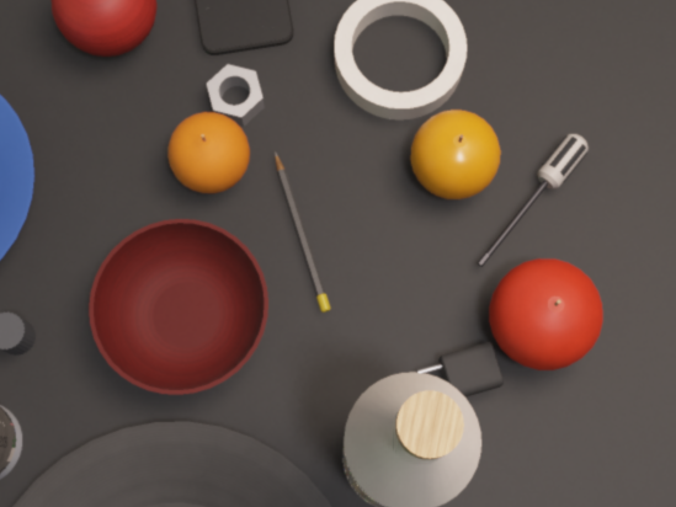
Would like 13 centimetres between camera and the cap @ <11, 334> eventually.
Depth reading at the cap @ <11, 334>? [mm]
754mm
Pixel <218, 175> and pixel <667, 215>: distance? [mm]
343mm
